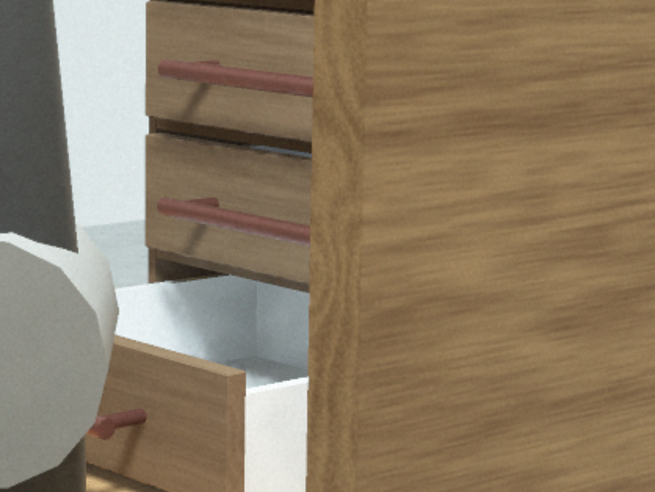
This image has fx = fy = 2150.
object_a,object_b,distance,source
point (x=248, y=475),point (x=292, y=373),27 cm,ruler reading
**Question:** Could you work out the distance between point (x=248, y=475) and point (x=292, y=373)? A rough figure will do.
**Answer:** 27 cm

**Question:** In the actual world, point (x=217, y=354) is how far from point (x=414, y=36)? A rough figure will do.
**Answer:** about 80 cm

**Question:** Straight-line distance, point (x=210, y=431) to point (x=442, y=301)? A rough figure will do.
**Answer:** about 48 cm

